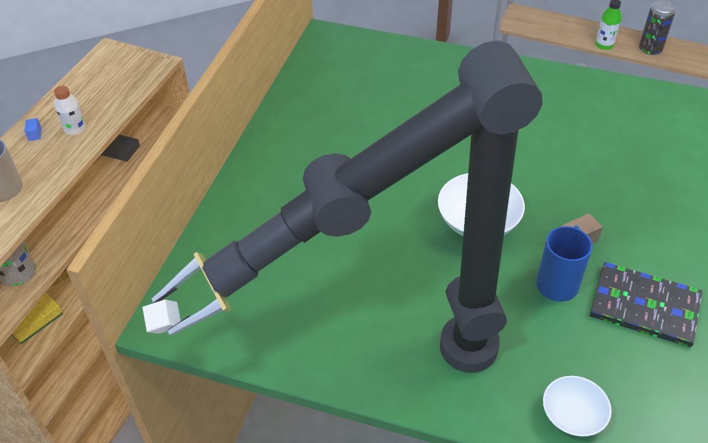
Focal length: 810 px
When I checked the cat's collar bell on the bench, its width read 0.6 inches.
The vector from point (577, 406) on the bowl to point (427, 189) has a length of 20.7 inches.
